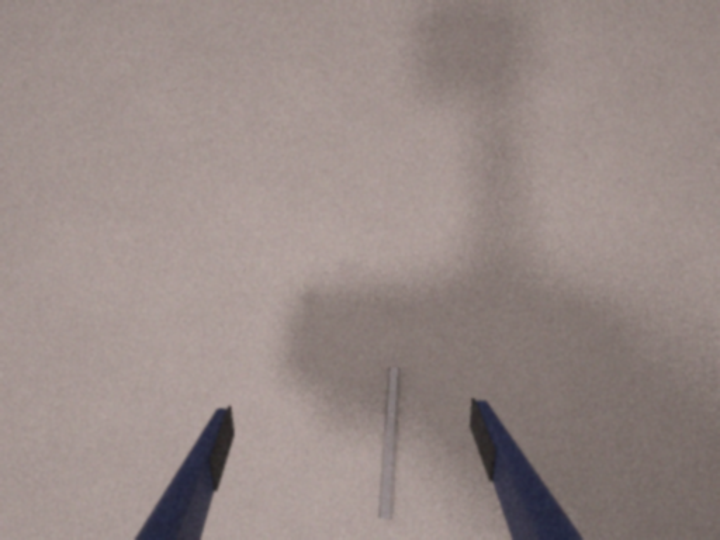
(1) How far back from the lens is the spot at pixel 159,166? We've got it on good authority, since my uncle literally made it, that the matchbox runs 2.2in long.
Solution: 10.9in
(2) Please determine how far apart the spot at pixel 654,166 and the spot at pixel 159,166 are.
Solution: 10.3in
